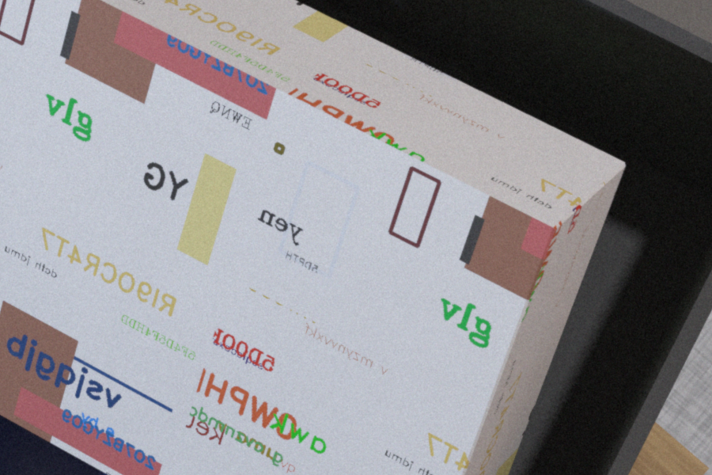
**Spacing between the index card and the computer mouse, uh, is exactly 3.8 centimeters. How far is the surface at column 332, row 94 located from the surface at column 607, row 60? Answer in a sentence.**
A straight line from the surface at column 332, row 94 to the surface at column 607, row 60 would be 17.2 centimeters long.

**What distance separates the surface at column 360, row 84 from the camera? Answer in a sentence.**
The surface at column 360, row 84 is at a depth of 93.1 centimeters.

